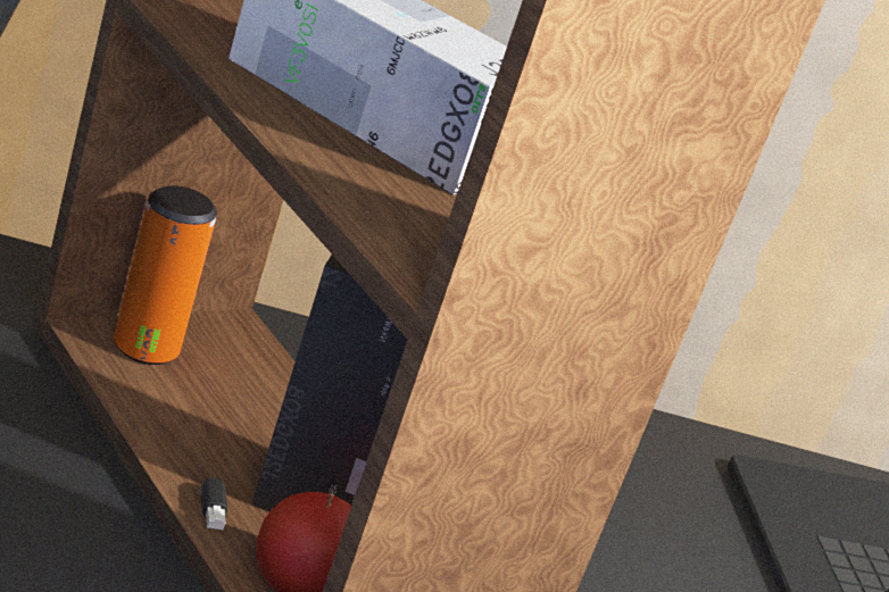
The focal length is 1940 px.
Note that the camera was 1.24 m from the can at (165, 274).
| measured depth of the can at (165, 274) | 1.24 m |
